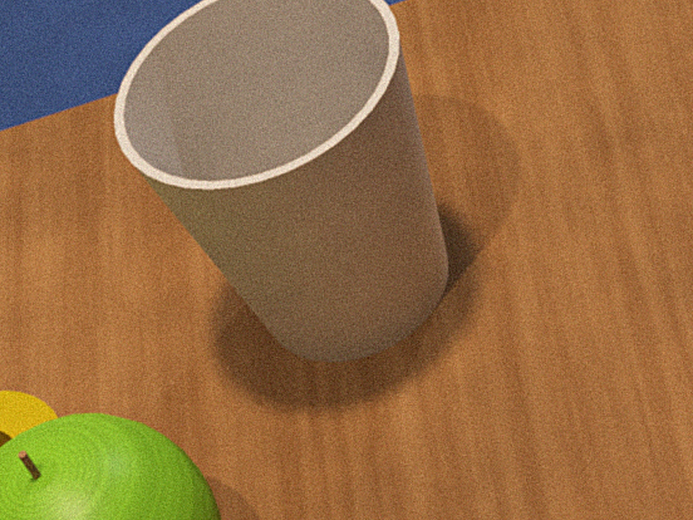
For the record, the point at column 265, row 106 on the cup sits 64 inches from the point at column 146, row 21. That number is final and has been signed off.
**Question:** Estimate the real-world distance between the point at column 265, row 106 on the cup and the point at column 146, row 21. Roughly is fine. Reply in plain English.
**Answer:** Straight line: 64 inches.

